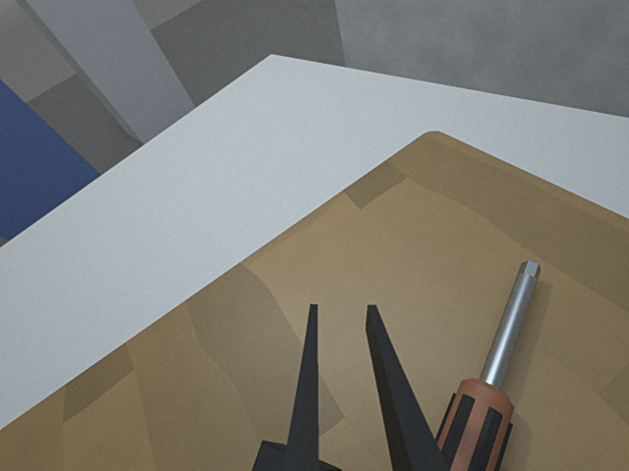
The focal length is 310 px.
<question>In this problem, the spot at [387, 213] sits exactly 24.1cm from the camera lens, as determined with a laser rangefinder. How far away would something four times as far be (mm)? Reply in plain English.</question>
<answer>Going by the figure you gave, it's 964mm.</answer>
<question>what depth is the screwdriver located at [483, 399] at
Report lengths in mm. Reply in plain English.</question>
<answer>The range from the camera to the screwdriver located at [483, 399] is 137mm.</answer>
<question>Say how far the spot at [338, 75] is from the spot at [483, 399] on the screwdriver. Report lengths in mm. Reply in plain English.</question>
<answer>Going straight from the spot at [483, 399] on the screwdriver to the spot at [338, 75] covers 376mm.</answer>
